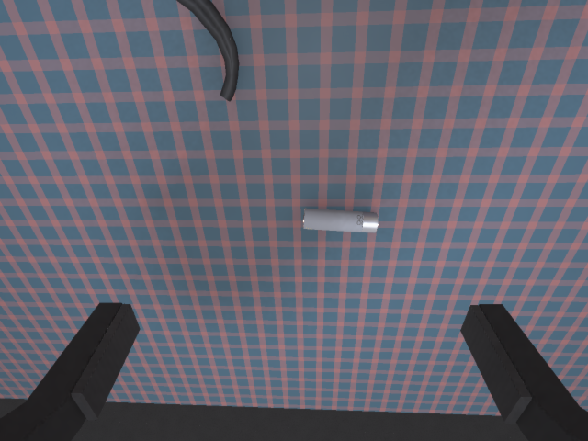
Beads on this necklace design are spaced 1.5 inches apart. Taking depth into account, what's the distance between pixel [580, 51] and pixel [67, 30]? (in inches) Approximately 10.7 inches
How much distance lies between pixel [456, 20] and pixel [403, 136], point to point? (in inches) Approximately 2.5 inches
